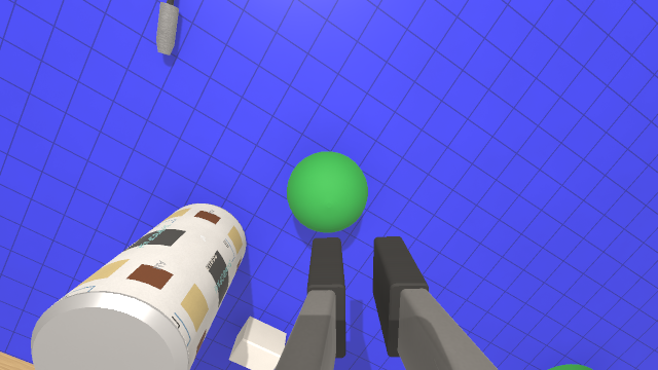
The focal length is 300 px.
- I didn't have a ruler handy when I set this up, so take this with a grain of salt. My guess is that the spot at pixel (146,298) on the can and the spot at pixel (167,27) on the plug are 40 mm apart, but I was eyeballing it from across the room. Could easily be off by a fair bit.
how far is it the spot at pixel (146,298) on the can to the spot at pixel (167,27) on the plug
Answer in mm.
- 168 mm or so.
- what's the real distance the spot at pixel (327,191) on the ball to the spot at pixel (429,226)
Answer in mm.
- ~115 mm
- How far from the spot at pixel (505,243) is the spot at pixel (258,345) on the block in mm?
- Approximately 226 mm.
